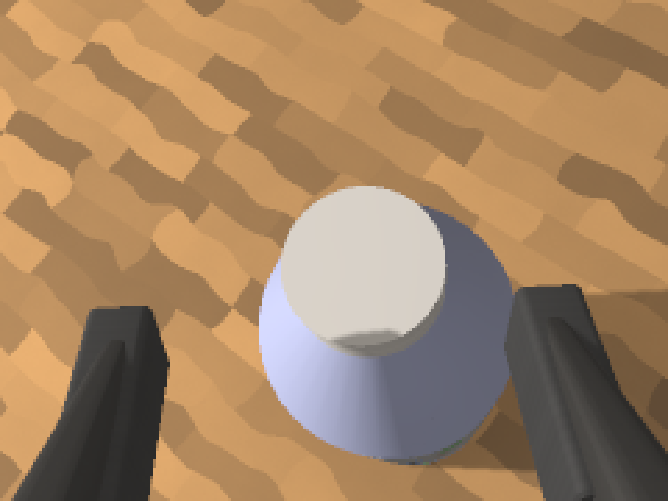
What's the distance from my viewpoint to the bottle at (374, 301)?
12.5 cm

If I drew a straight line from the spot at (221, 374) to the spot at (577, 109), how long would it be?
19.3 cm

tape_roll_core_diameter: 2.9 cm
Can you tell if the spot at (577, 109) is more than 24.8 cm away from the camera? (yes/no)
yes

